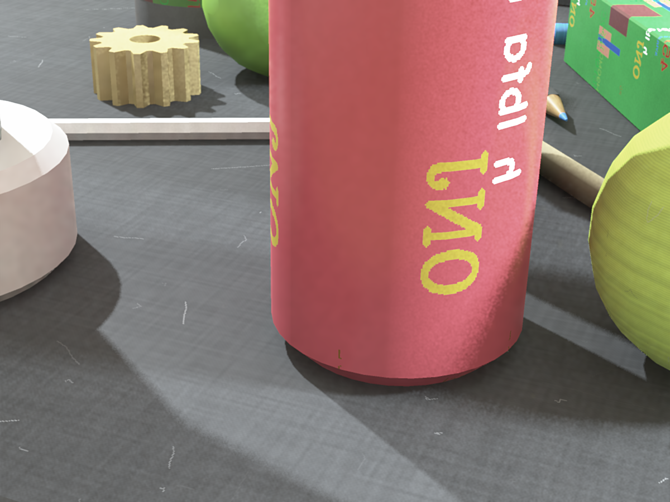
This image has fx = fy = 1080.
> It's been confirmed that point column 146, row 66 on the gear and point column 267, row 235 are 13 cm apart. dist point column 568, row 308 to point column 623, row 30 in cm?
17.7 centimeters.
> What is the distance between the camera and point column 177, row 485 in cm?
21.3 centimeters.
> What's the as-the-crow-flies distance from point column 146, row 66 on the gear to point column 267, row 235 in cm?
13 centimeters.
